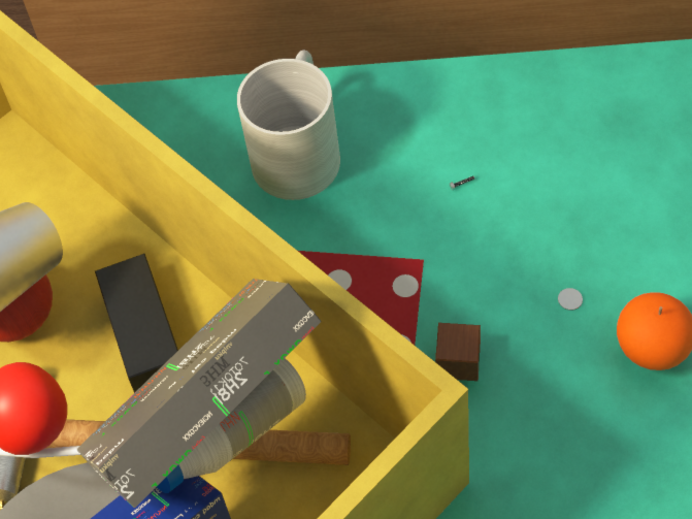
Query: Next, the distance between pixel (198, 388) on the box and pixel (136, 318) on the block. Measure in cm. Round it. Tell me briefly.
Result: Around 24 cm, point to point.
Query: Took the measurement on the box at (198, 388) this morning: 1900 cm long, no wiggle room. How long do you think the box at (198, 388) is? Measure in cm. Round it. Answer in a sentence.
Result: Roughly 19 cm. The 1900 cm figure must have the wrong number or unit.
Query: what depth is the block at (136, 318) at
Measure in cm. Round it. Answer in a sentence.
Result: It's 125 cm away.
